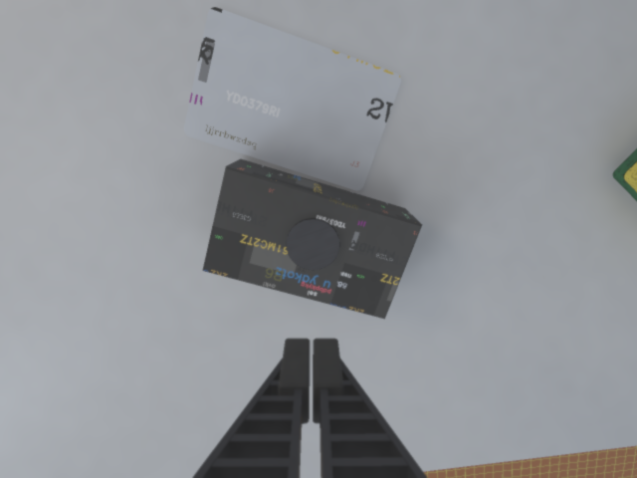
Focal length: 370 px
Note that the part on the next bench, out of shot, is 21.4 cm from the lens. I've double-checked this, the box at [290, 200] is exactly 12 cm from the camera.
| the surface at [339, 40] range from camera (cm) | 12.9 |
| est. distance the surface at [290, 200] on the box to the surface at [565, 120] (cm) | 10.8 |
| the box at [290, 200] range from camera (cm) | 12 |
